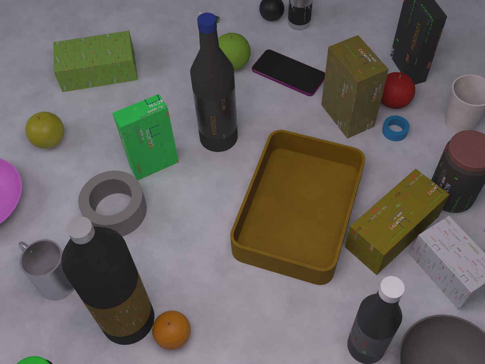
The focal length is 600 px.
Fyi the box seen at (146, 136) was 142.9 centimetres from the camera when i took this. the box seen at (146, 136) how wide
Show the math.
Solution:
Distance ≈ 142.9 cm (as stated)
Opposite edges: (122, 145), (172, 129)
Size in pixels = √((172 - 122)² + (145 - 129)²) = 52 px
True size = distance × size in pixels / focal length = 142.9 × 52 / 600 = 12.4 cm
